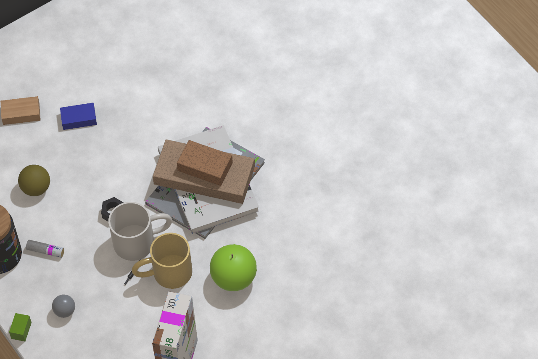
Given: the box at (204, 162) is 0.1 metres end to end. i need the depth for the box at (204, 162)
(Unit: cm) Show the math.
Actual span = 10.0 cm (as stated)
Edges: (181, 154), (228, 171)
Span in pixels = √((228 - 181)² + (171 - 154)²) = 50 px
Focal length ≈ 1670 px
Depth = focal length × actual span / span in pixels = 1670 × 10.0 / 50 = 334.0 cm
